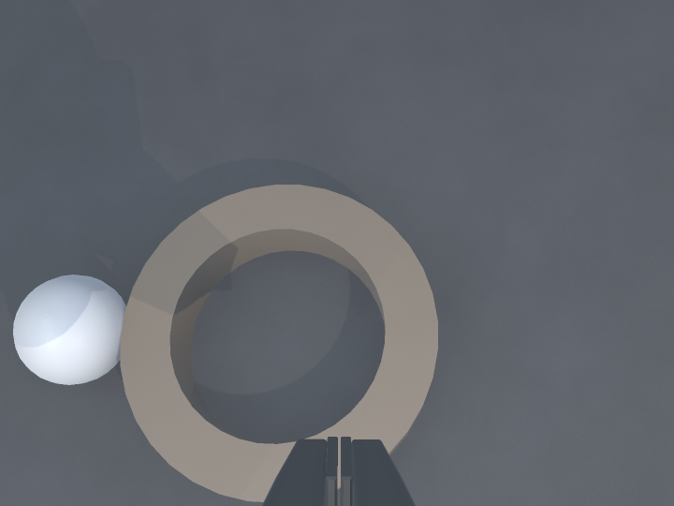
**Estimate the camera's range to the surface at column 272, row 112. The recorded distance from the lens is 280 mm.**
280 mm

